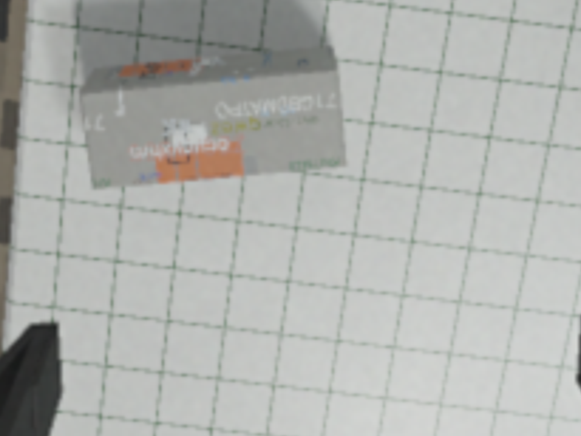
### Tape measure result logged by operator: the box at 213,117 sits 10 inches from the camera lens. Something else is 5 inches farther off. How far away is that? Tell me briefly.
Going by the figure you gave, it's 15 inches.

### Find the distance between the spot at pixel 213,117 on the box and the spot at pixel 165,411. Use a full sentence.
A string stretched from the spot at pixel 213,117 on the box to the spot at pixel 165,411 would measure 3.8 inches.

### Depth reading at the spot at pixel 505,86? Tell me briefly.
The spot at pixel 505,86 sits 11 inches from the camera.

